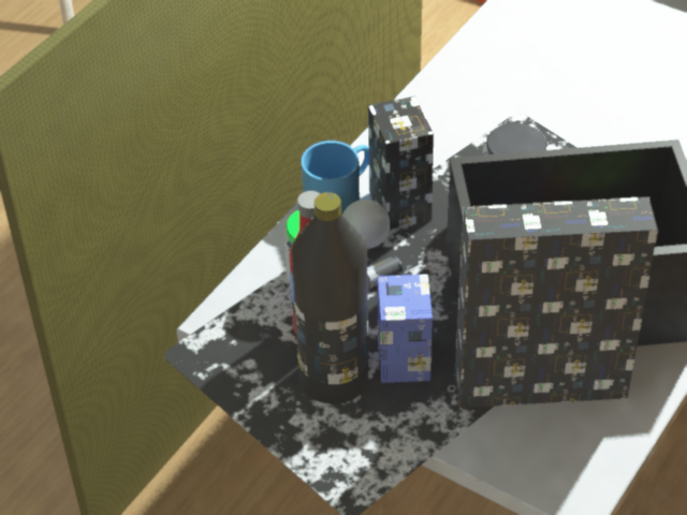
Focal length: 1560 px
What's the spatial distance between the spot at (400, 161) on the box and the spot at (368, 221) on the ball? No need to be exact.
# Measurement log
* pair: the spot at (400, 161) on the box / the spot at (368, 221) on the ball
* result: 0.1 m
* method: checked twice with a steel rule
You said it's 0.1 m.
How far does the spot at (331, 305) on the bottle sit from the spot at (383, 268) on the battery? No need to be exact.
I get 0.3 m.
